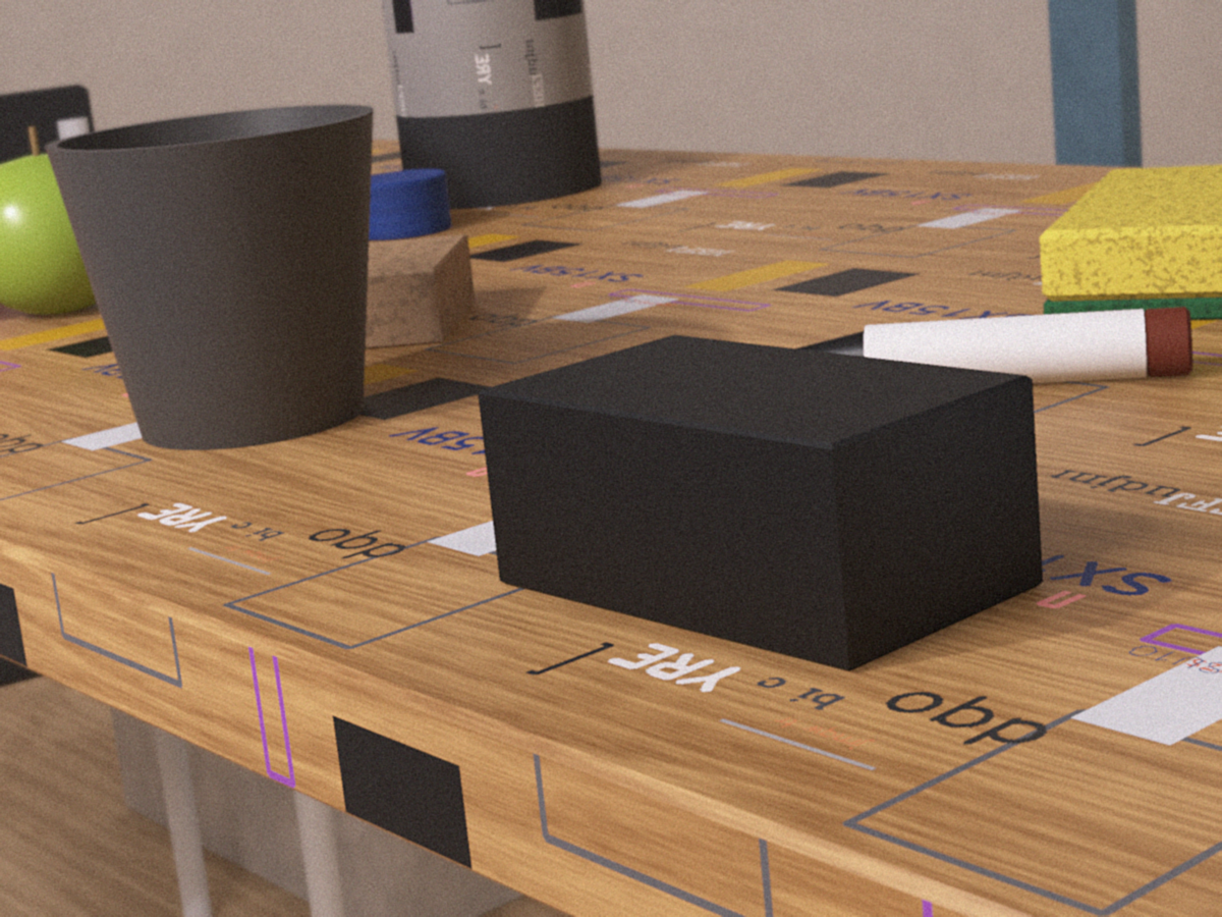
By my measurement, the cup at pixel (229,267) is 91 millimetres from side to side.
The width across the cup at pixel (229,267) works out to 91 millimetres.
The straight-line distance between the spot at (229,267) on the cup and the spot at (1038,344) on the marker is 260 millimetres.
